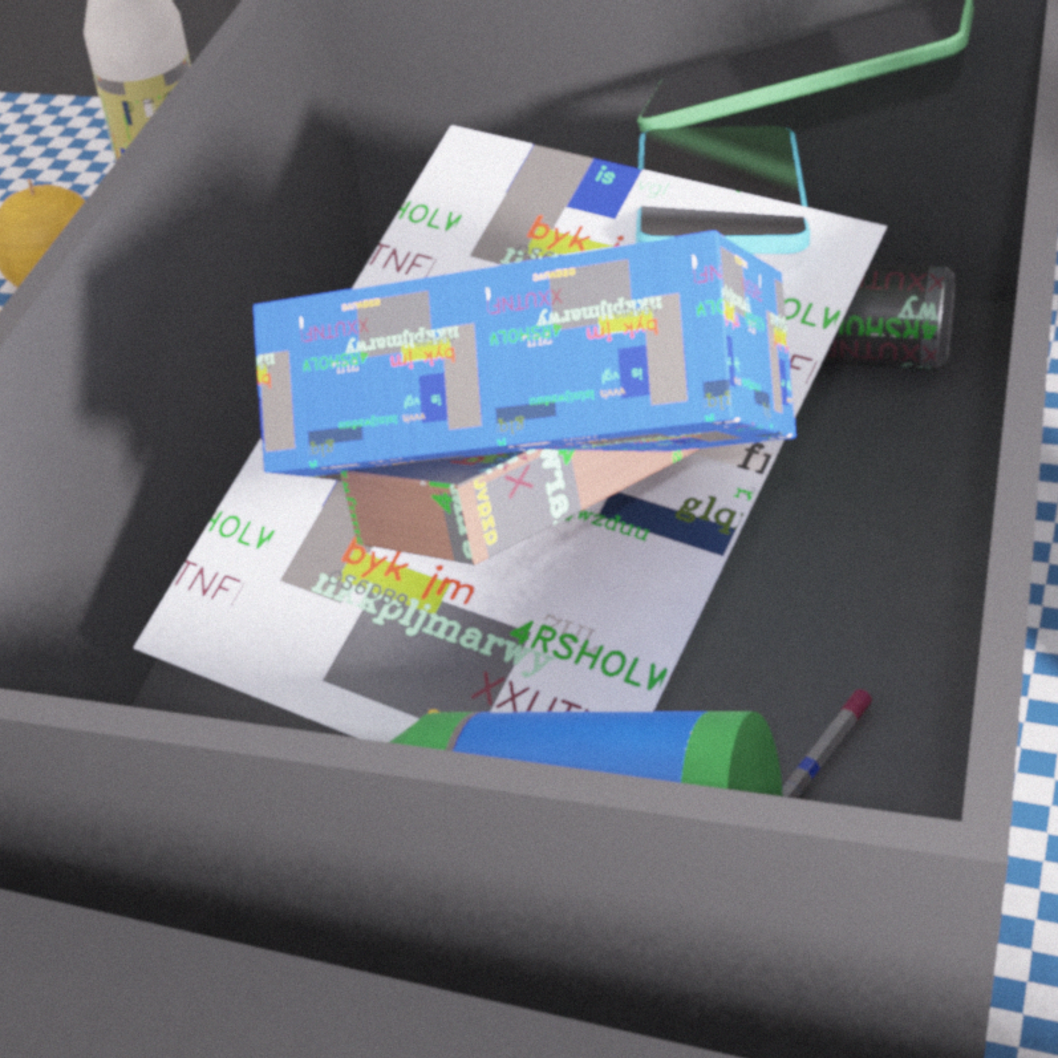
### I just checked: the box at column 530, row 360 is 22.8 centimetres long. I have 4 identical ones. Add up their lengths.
91.2 centimetres

